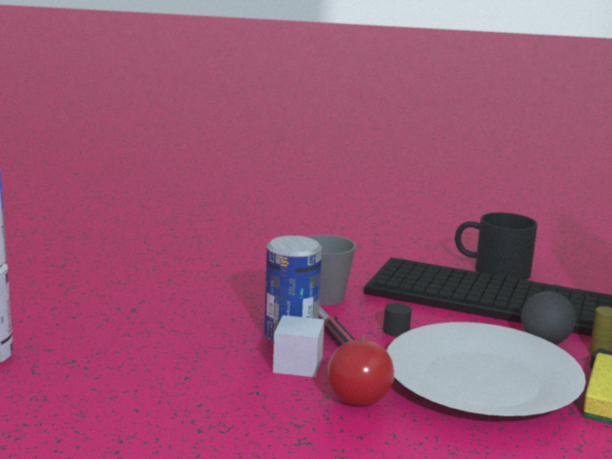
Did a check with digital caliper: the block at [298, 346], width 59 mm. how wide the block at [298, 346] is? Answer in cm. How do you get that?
Real size = 5.9 cm (as stated)
No estimate is needed, so the answer is 5.9 cm.
